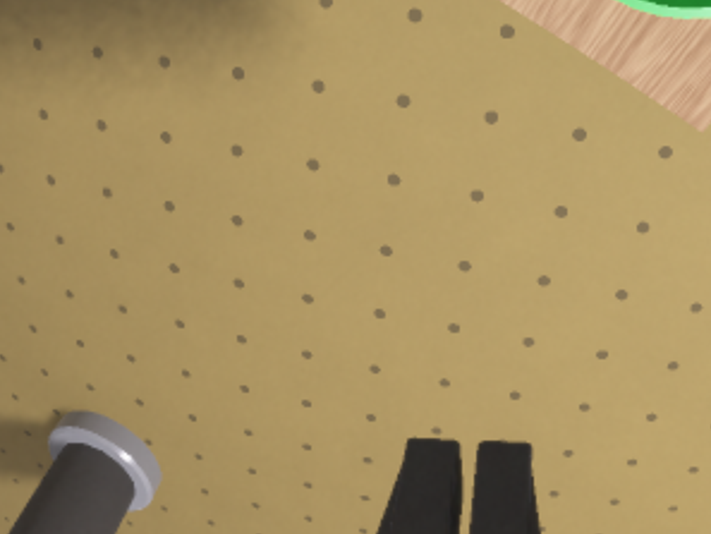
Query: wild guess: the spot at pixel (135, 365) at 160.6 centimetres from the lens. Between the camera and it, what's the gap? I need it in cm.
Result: It's 46.5 centimetres away.
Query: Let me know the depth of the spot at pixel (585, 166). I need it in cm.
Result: I'd say 31.4 centimetres.
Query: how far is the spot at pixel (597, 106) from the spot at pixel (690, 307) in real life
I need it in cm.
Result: Somewhere around 12.1 centimetres.
